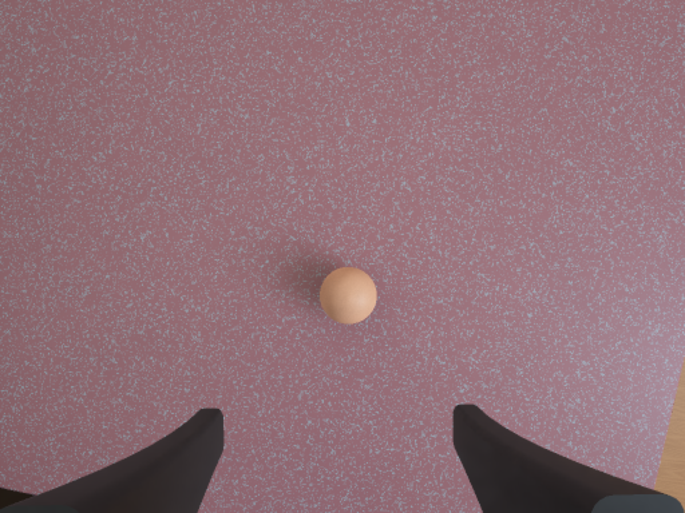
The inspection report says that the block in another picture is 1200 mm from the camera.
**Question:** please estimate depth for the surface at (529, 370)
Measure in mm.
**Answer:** 359 millimetres

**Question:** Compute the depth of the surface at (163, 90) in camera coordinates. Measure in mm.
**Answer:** 356 millimetres

